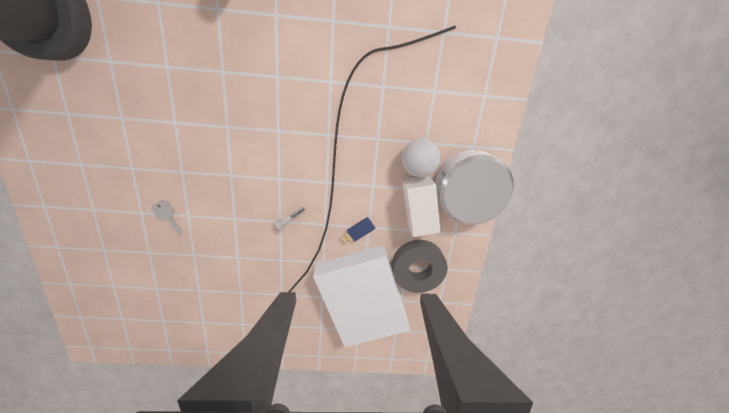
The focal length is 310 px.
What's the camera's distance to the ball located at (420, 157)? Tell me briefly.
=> About 0.323 m from the camera.
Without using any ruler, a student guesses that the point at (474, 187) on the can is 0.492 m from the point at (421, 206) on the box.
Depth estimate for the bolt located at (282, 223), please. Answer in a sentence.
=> It's roughly 0.382 m from the lens.
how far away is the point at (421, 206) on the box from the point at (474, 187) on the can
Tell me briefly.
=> Just about 0.063 m.
